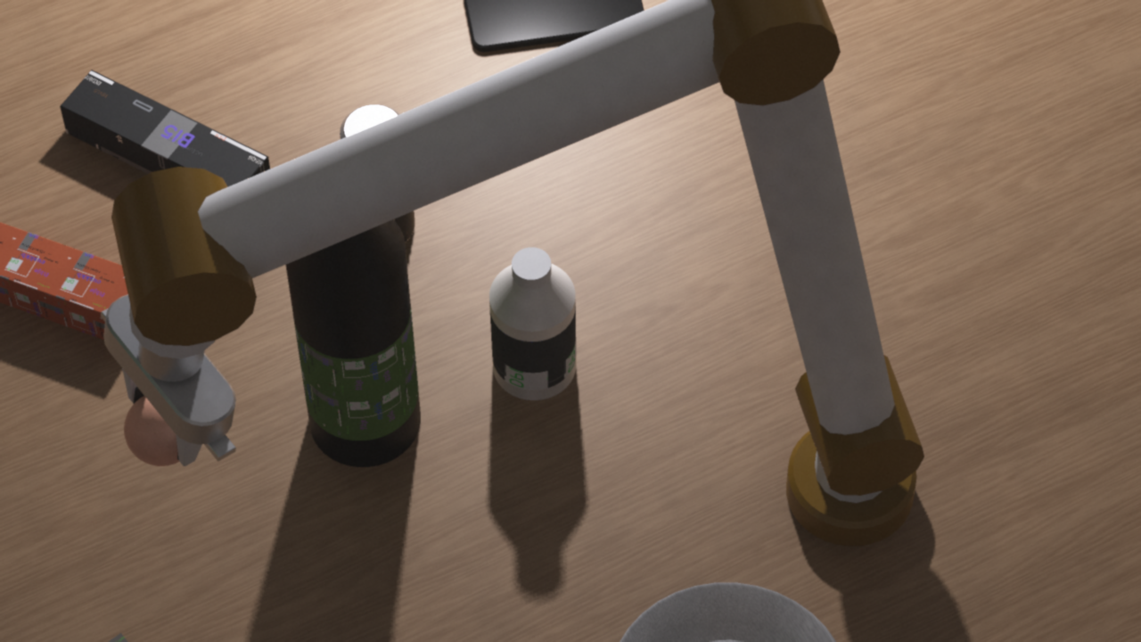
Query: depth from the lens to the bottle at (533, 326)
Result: 2.29 m.
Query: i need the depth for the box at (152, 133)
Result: 2.47 m.
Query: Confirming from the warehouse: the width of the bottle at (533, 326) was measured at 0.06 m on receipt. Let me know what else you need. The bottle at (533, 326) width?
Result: 0.06 m.
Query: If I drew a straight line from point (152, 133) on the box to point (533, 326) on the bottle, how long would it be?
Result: 0.37 m.
